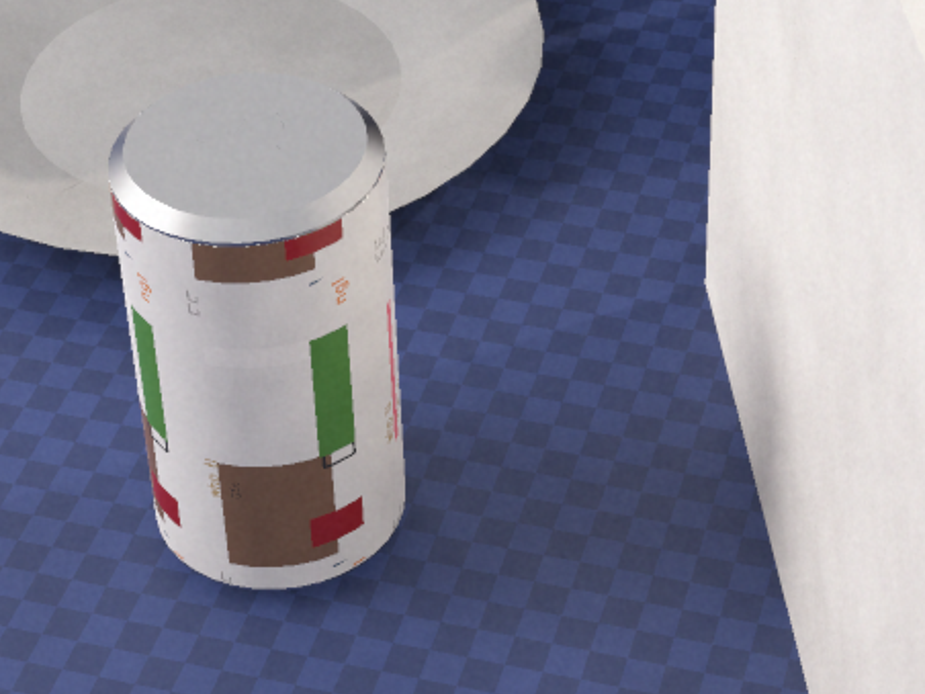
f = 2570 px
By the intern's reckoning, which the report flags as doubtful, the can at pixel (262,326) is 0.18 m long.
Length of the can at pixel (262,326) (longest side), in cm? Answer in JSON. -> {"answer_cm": 13.2}
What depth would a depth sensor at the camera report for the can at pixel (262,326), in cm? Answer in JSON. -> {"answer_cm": 60.2}
